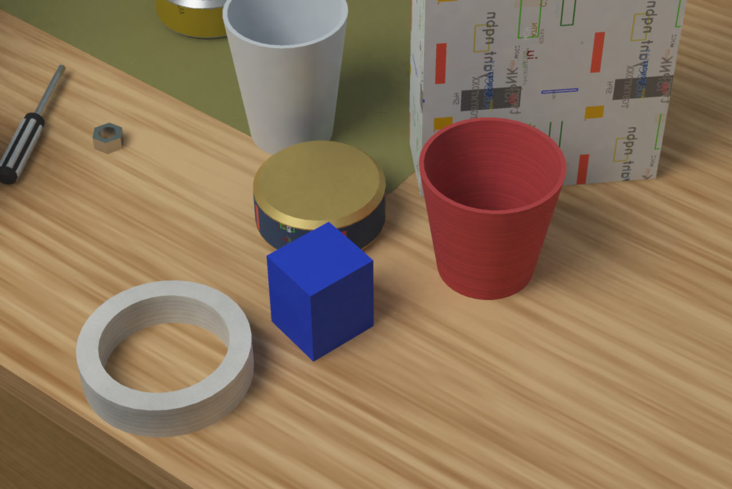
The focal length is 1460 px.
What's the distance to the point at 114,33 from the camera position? Its depth is about 43.4 in.
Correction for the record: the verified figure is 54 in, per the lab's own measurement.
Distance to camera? According to the information above, 54 in.
